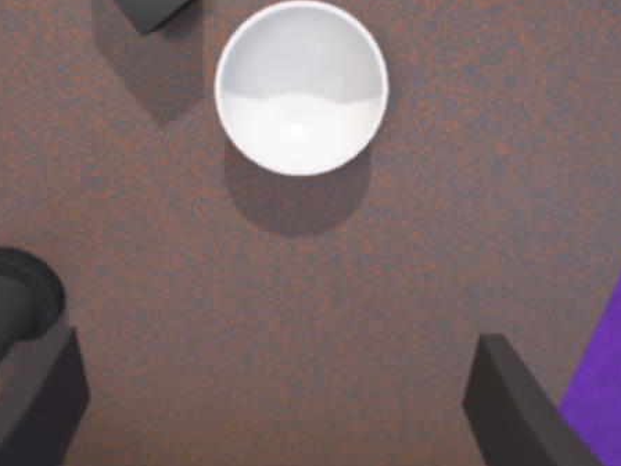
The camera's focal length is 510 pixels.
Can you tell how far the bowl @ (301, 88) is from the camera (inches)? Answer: Looks like 14.4 inches.
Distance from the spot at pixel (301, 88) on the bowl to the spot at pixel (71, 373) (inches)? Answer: It's about 11.7 inches.
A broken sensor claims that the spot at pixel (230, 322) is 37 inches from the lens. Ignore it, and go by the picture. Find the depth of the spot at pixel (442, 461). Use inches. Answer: Roughly 21.6 inches from the viewpoint.
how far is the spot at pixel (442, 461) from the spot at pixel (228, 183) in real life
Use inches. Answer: Close to 14.8 inches.
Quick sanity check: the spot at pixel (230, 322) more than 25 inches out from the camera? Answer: No
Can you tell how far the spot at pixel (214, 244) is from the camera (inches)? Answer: Maybe 16.8 inches.
